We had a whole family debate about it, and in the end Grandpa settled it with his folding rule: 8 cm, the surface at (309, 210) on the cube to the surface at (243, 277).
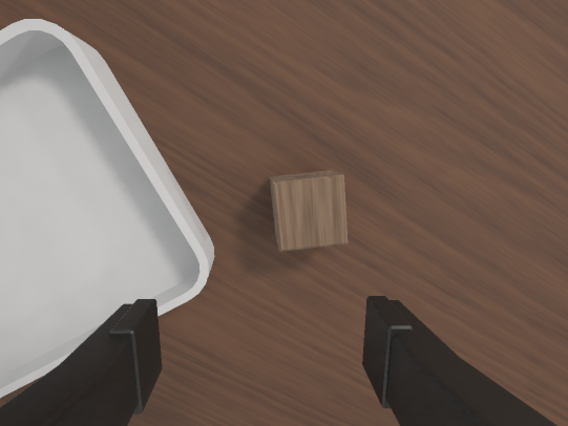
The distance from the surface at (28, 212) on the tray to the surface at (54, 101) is 7 cm.
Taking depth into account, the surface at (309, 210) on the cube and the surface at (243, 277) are 8 cm apart.
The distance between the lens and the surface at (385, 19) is 22 cm.
